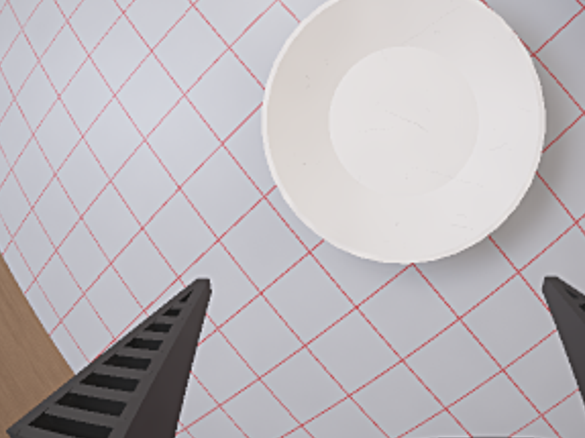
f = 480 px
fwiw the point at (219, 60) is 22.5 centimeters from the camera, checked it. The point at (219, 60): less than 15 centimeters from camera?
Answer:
No.
